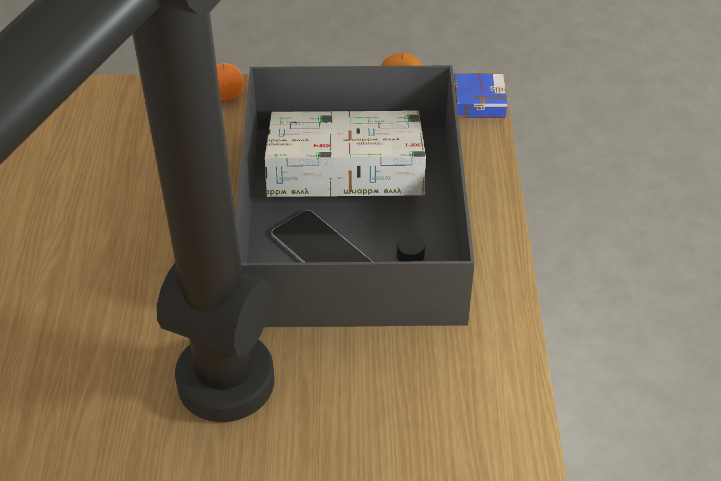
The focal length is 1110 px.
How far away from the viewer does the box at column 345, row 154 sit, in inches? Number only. 60.4
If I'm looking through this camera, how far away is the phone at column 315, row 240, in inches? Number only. 60.9
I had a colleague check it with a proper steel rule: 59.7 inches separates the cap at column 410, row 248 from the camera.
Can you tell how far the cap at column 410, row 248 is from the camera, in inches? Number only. 59.7
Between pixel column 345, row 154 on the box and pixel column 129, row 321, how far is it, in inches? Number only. 14.6
